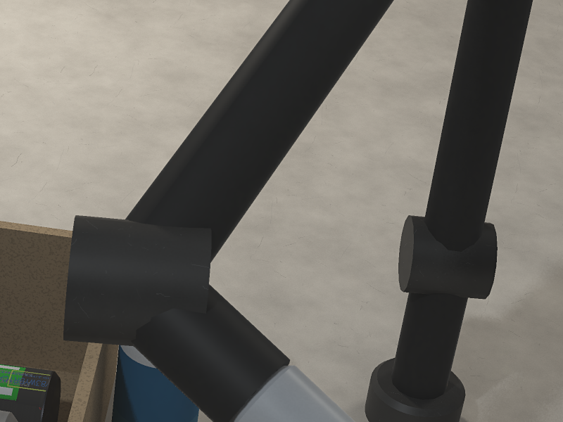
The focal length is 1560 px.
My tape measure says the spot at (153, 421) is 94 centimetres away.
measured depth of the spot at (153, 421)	94 centimetres
